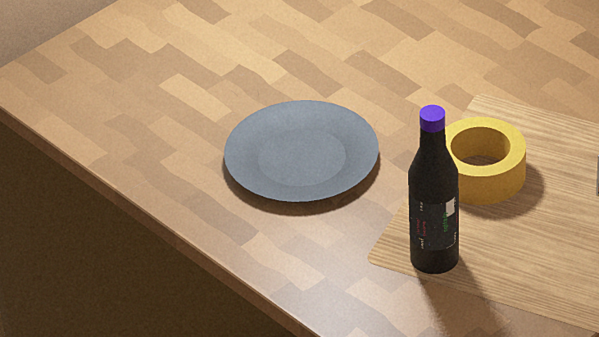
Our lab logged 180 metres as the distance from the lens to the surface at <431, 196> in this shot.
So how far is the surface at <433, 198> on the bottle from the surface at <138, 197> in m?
0.42 metres

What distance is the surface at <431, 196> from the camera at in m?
It looks closer to 2.65 metres, so I'd double-check that 180 metres.

